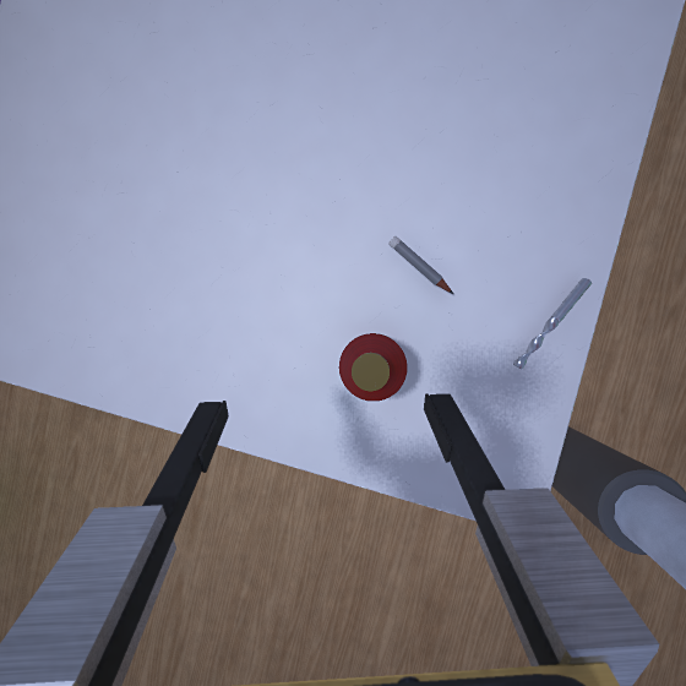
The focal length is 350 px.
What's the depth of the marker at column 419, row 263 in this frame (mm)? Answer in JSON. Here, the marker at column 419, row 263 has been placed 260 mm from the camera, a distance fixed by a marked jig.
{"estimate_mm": 260}
